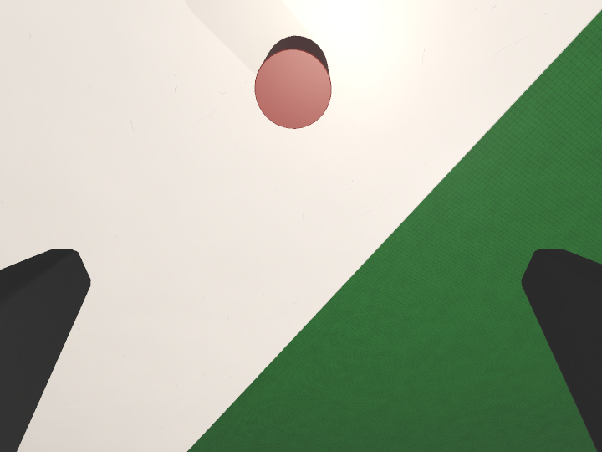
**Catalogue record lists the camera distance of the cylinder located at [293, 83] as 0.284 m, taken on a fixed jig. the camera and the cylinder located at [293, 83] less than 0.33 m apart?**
Yes

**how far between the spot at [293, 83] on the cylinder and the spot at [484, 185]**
Straight line: 1.44 m.

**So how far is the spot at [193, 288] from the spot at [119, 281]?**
Straight line: 0.104 m.

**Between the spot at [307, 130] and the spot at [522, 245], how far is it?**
Straight line: 1.648 m.

